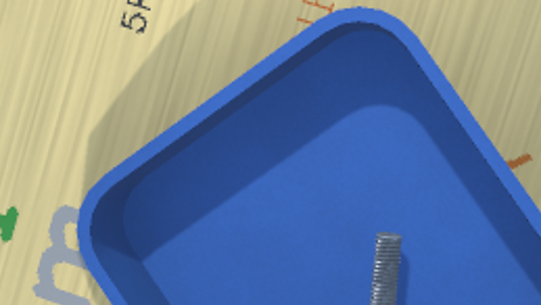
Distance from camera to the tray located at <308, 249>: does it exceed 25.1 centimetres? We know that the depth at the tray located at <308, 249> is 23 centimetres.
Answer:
no
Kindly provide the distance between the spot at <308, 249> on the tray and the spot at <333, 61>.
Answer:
~5.7 centimetres
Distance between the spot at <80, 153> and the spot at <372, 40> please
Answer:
~9.9 centimetres
